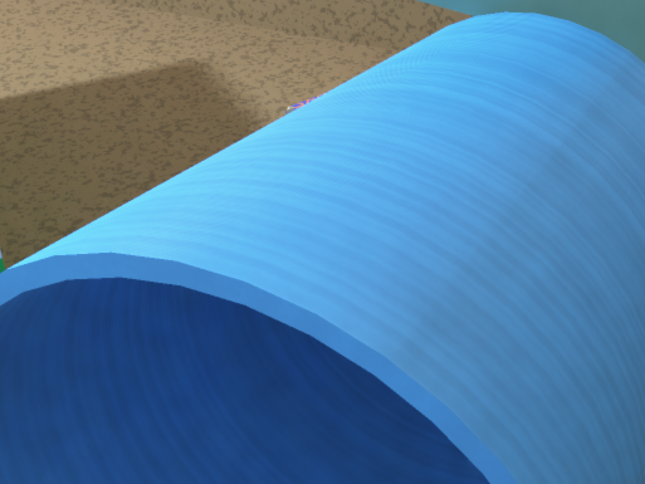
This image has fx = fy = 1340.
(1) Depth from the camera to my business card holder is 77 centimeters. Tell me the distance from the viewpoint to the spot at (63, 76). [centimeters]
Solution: It's about 39.8 centimeters away.
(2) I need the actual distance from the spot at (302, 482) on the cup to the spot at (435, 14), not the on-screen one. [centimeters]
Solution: ~19.8 centimeters
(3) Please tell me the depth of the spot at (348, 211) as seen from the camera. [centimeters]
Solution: Around 15 centimeters.
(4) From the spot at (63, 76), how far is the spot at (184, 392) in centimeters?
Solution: 20.5 centimeters
